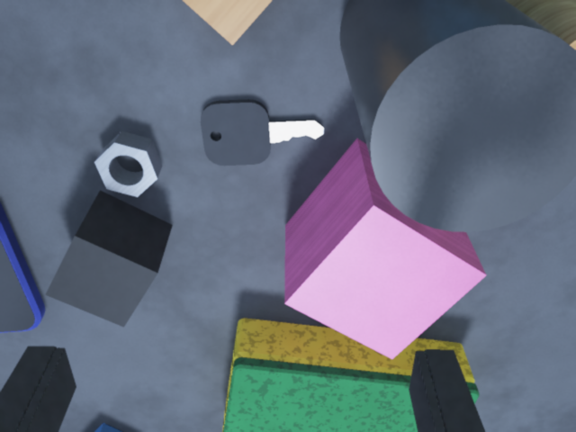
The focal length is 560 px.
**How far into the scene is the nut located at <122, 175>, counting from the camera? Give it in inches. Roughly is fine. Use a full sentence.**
Relative to the camera, the nut located at <122, 175> sits at a depth of 8 inches.

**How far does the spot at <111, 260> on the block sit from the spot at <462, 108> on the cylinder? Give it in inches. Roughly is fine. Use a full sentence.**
Going straight from the spot at <462, 108> on the cylinder to the spot at <111, 260> on the block covers 5 inches.

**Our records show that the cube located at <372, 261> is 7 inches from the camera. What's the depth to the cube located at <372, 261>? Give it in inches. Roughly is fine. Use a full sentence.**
The cube located at <372, 261> sits 7 inches from the camera.

